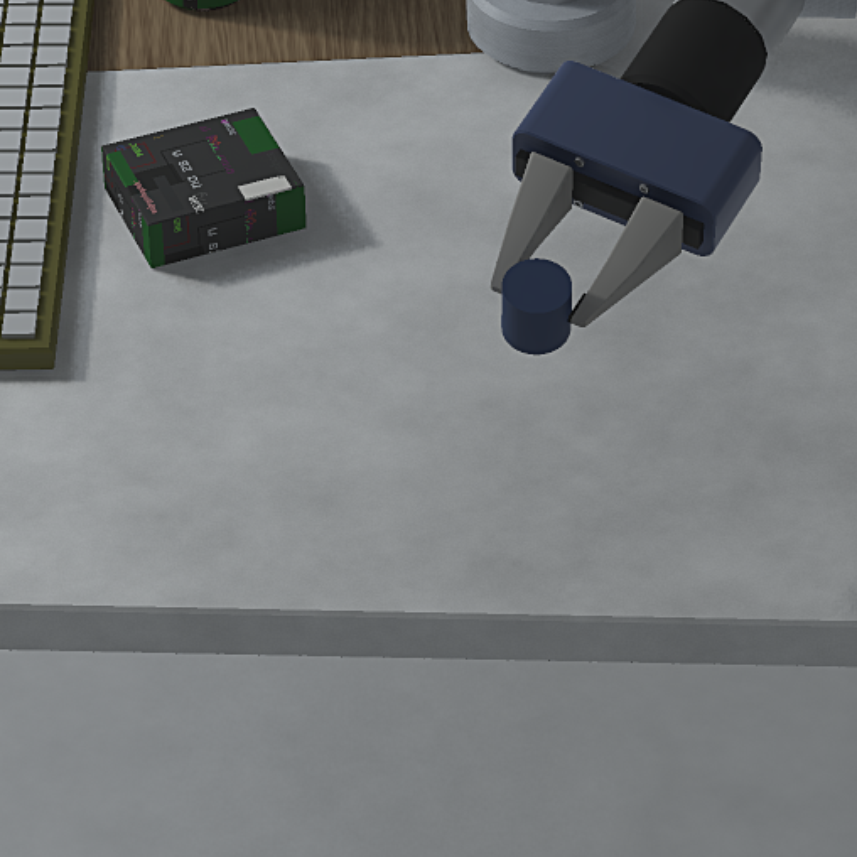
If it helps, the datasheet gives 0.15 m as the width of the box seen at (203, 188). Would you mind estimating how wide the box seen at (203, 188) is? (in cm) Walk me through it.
Physical span ~ 15.0 cm (as stated)
There's nothing to calculate: the width is 15.0 cm.
